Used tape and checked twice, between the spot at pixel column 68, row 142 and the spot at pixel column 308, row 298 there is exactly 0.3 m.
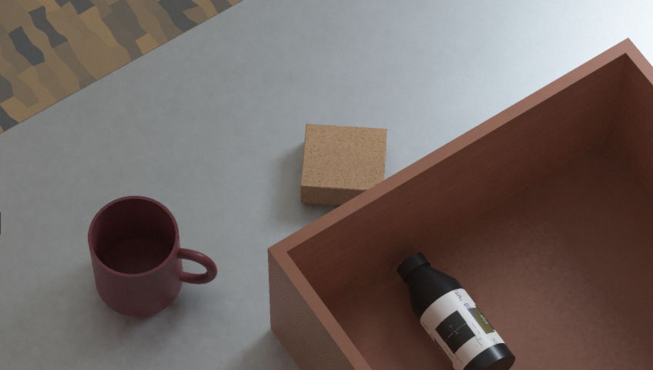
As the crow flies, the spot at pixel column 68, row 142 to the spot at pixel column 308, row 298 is 0.3 m.
